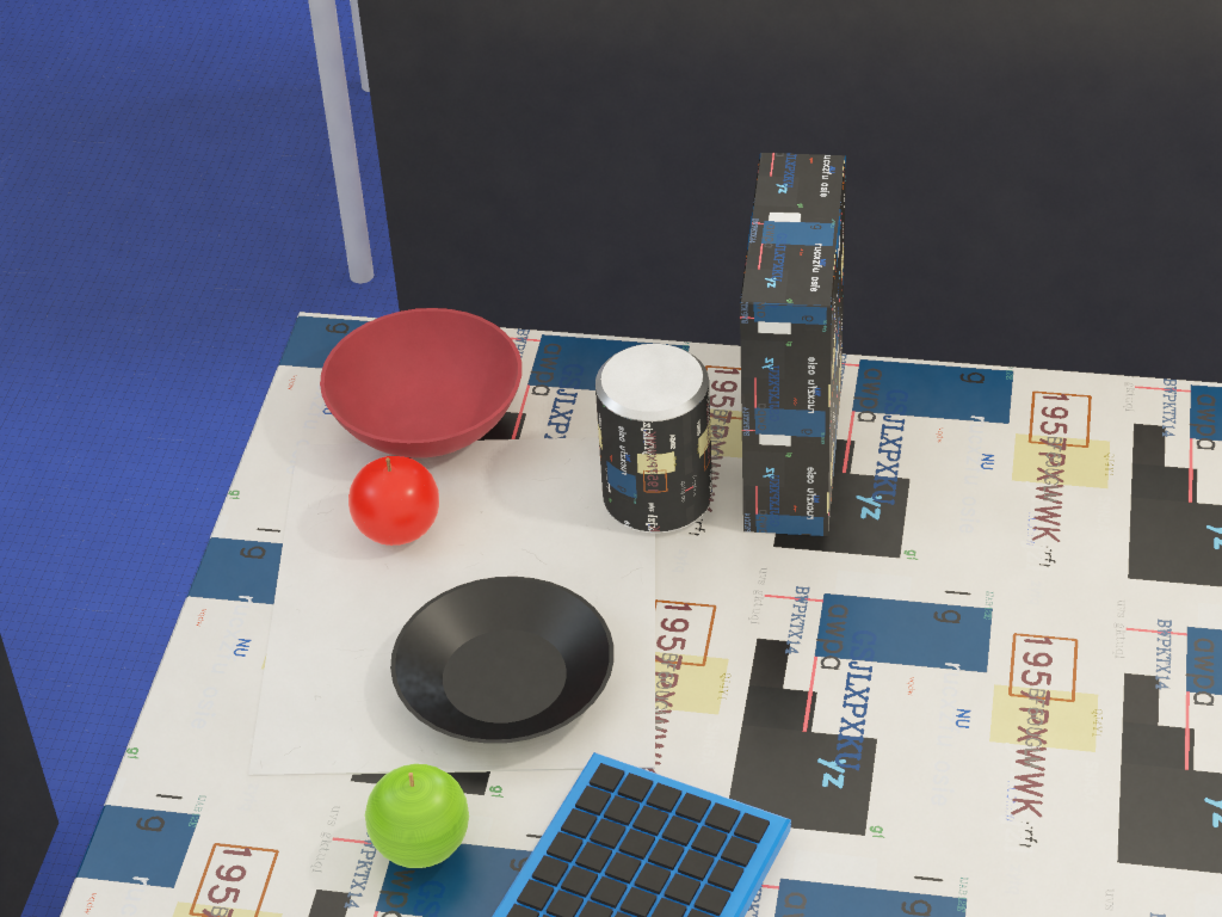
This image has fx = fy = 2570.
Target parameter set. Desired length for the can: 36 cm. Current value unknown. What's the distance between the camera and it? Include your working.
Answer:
Real size ≈ 12.5 cm
Opposite edges: (651, 344), (656, 531)
Apparent size = √((656 - 651)² + (531 - 344)²) = 187 px
Depth = focal length · real size / apparent size = 2570 · 12.5 / 187 = 171.8 cm
